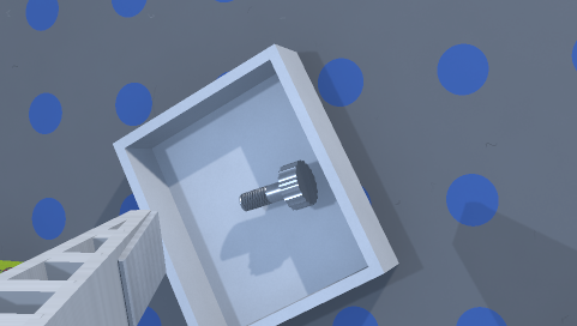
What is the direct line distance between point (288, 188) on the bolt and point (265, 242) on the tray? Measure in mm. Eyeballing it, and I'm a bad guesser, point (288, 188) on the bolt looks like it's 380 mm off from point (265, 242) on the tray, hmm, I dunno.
Approx. 36 mm
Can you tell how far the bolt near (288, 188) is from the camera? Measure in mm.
Approx. 250 mm
